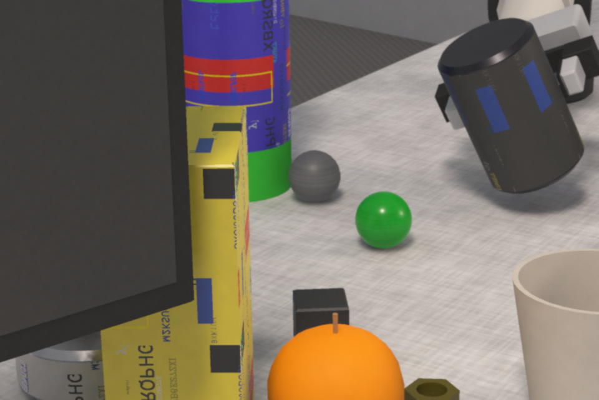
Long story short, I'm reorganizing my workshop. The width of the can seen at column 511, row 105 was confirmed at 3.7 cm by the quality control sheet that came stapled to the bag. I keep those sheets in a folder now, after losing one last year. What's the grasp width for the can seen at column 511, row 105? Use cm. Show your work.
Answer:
True size = 3.7 cm (given)
There's nothing to calculate: the width is 3.7 cm.
